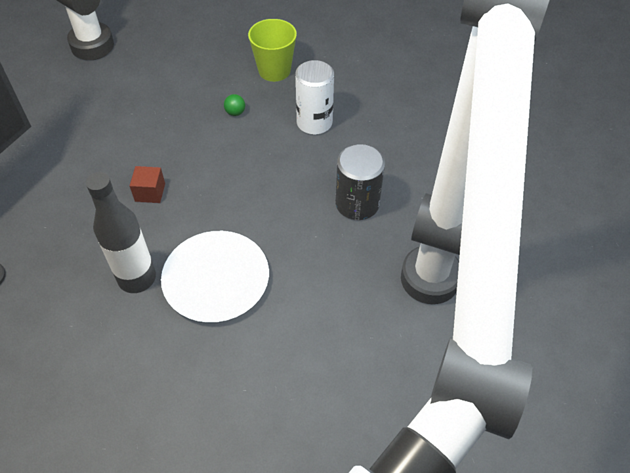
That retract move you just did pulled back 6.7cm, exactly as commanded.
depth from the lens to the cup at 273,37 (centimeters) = 129.2
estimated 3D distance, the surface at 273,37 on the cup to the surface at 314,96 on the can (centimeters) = 23.1
